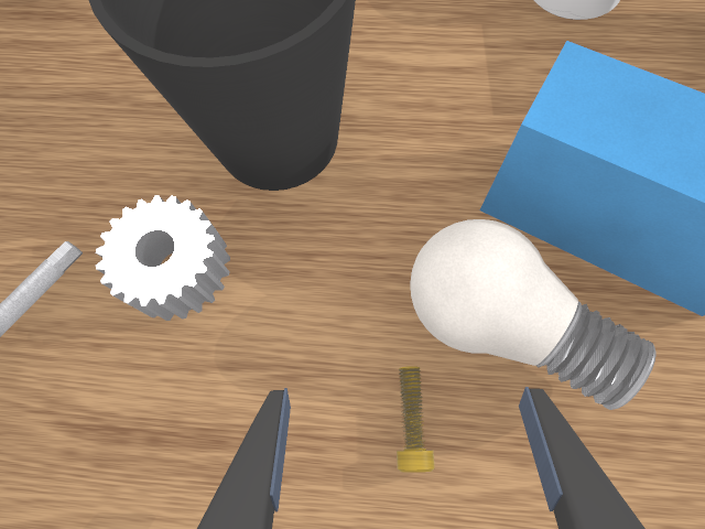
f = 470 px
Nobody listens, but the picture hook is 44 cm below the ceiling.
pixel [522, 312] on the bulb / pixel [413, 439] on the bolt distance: 5.6 cm
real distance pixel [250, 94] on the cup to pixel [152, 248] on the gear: 8.1 cm
